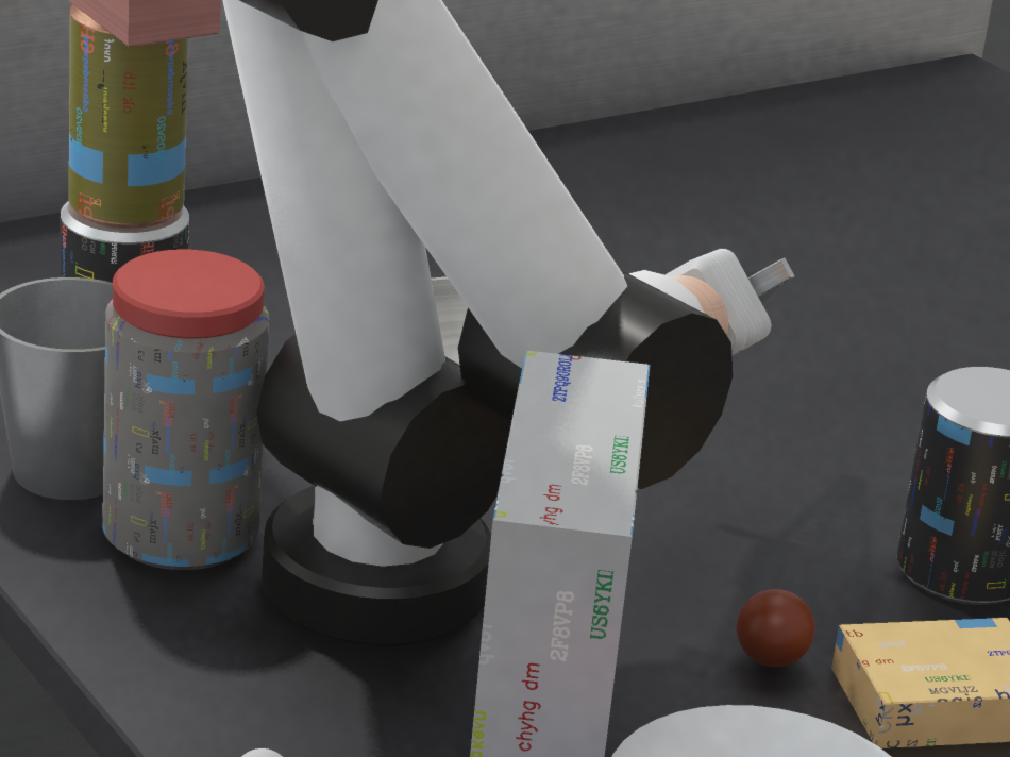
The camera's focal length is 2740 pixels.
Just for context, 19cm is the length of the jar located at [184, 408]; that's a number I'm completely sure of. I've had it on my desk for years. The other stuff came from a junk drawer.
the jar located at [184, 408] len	19cm.
